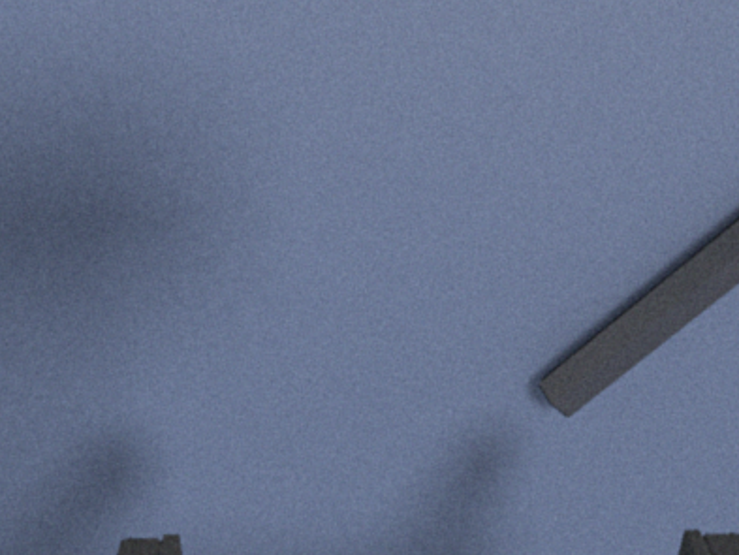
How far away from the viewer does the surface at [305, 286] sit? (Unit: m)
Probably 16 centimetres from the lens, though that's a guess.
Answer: 0.163
